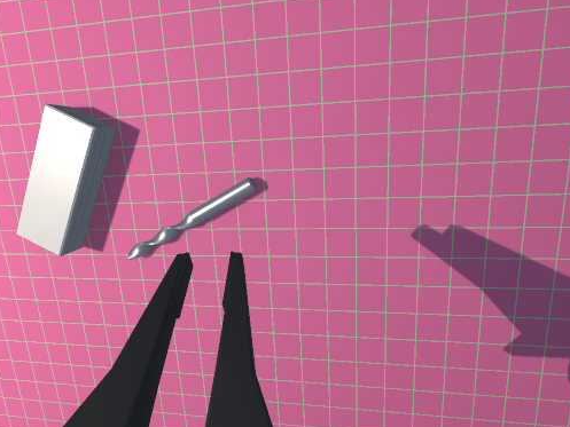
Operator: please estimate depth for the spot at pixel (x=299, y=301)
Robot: Around 0.262 m.
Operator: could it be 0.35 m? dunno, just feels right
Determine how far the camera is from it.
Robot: Approximately 0.262 m.
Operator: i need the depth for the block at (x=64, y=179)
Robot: That's 0.245 m.
